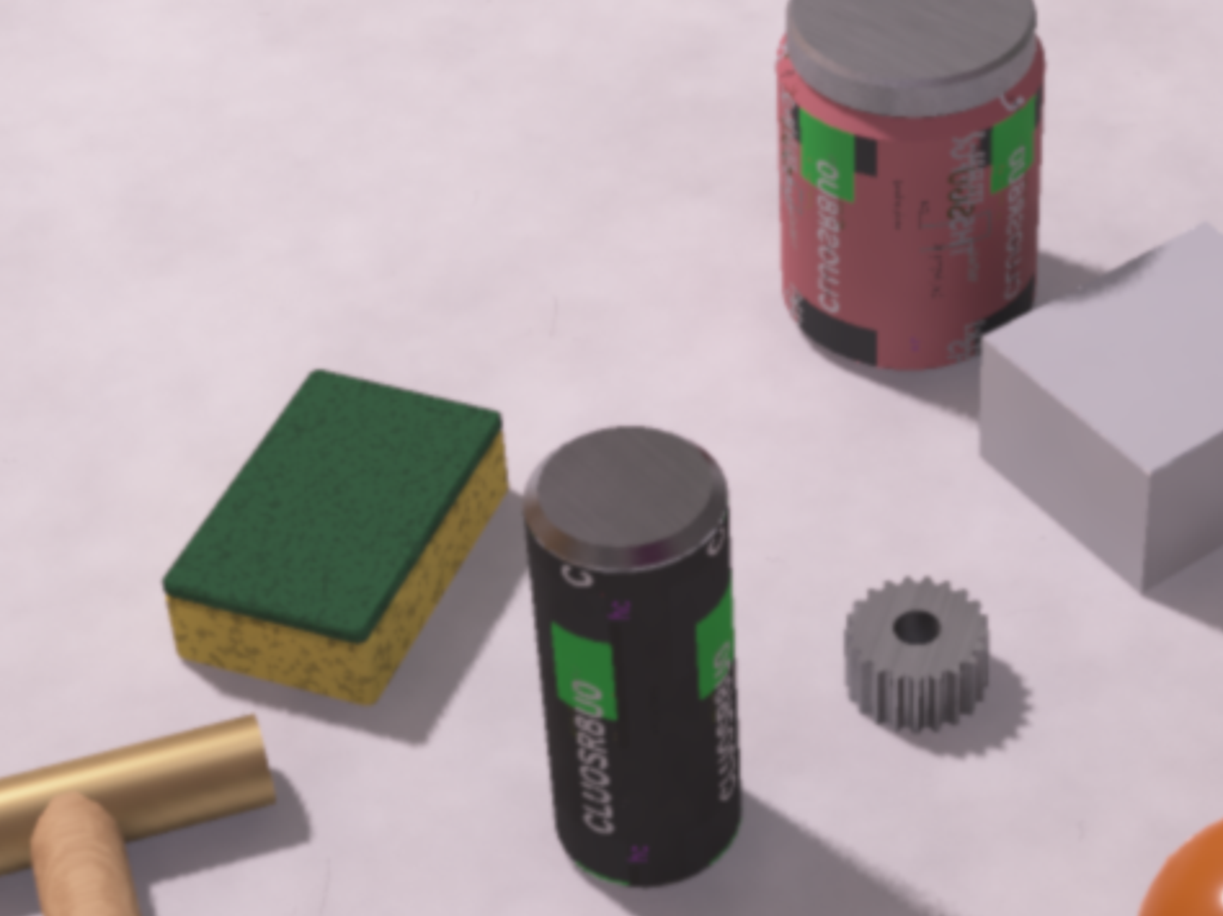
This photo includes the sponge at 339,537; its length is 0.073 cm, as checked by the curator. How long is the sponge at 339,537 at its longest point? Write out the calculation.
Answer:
0.073 cm can't be right, so I'll go by the picture.
Depth: about 96.5 cm
Opposite edges: (248, 675), (423, 392)
Apparent size = sqrt((423 - 248)^2 + (675 - 392)^2) = 333 px
Focal length: about 3190 px
Actual size = depth * apparent size / focal length = 96.5 * 333 / 3190 = 10.1 cm
